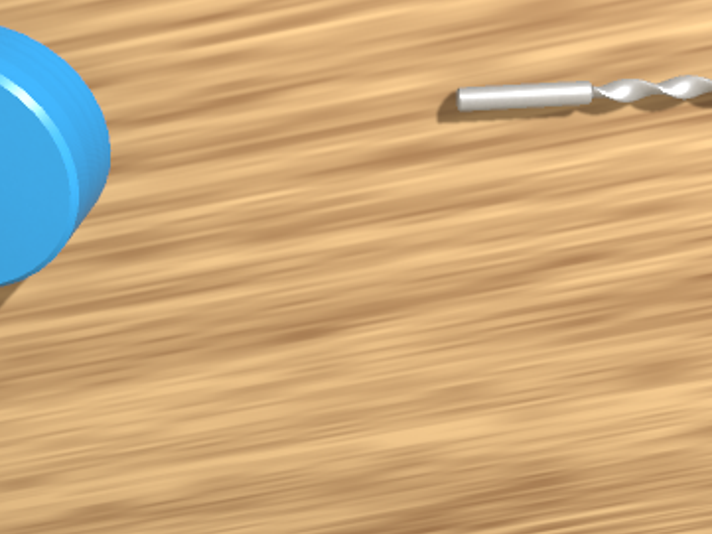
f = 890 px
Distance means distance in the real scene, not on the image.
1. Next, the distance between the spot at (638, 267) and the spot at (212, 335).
94 mm
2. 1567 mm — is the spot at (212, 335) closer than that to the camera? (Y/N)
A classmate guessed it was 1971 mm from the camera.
Y
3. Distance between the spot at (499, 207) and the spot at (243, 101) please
55 mm
